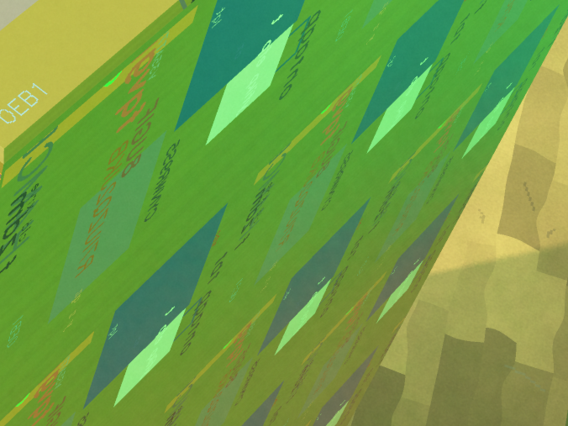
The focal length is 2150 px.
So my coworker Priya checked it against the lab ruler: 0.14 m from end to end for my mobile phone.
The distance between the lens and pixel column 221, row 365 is 0.34 m.
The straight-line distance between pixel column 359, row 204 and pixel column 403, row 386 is 0.23 m.
